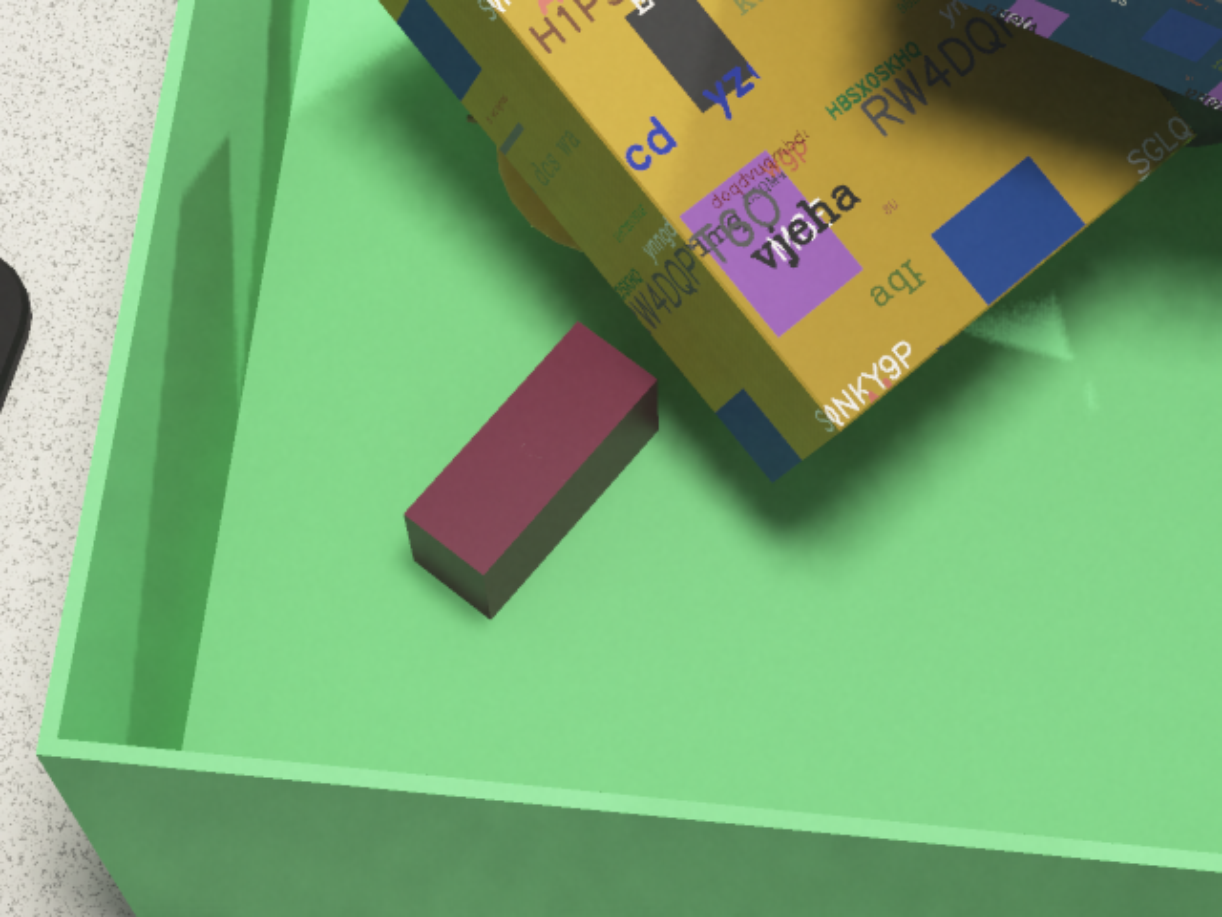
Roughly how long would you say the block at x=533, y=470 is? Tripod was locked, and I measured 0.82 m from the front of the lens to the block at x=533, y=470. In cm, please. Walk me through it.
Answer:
Distance ≈ 82.0 cm (given)
Edges: (437, 578), (629, 360)
Size in pixels = √((629 − 437)² + (578 − 360)²) = 290 px
Focal length ≈ 3150 px
Physical size = distance × size in pixels / focal length = 82.0 × 290 / 3150 = 7.5 cm
